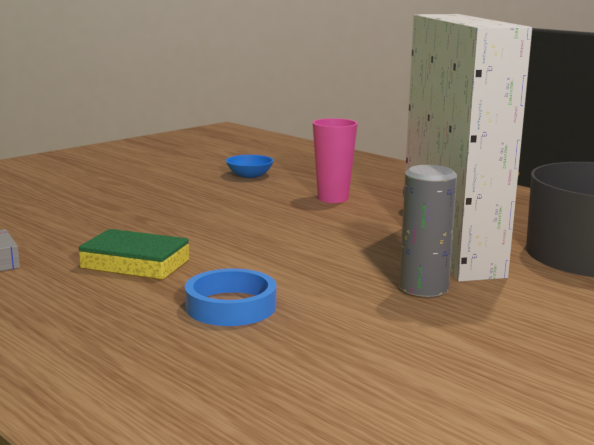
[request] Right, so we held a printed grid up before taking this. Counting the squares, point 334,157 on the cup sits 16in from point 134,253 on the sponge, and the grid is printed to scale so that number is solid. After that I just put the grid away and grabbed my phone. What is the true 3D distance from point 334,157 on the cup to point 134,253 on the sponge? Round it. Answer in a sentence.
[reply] The vector from point 334,157 on the cup to point 134,253 on the sponge has a length of 16in.
